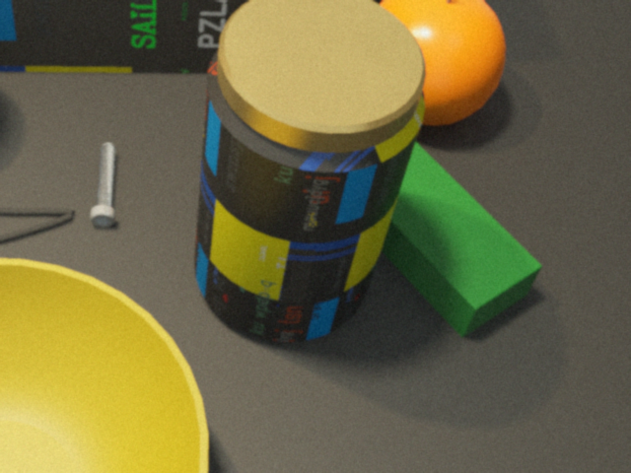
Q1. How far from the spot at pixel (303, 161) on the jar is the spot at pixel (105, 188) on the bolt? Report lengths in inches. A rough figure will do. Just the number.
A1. 7

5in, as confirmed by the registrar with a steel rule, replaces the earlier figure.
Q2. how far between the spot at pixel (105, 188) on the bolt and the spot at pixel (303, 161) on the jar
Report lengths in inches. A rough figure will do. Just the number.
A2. 5

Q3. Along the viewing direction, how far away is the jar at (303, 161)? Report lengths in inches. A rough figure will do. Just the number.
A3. 11

